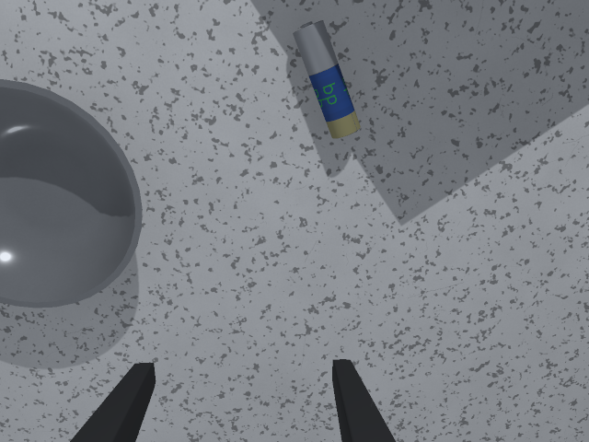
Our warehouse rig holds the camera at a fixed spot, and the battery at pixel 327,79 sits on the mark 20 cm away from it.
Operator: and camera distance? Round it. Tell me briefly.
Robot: Relative to the camera, the battery at pixel 327,79 sits at a depth of 20 cm.
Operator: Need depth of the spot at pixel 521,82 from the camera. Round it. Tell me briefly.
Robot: The spot at pixel 521,82 is at a depth of 22 cm.
